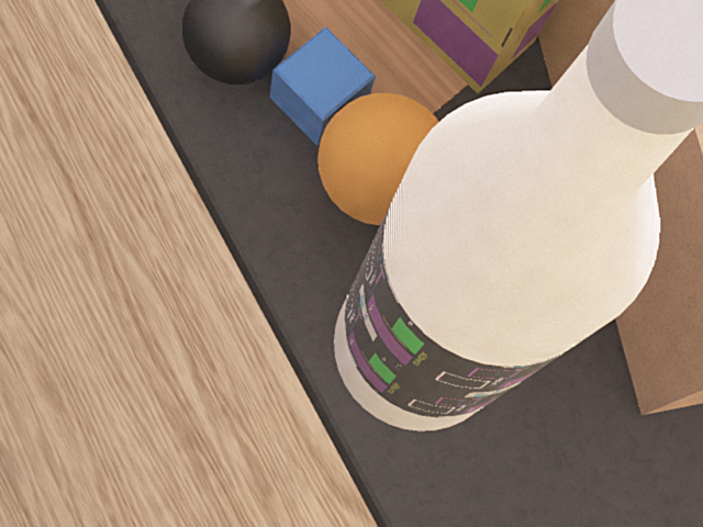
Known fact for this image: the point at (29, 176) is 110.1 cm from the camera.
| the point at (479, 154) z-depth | 23.1 cm |
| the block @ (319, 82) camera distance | 38.3 cm |
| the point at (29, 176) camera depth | 110.1 cm |
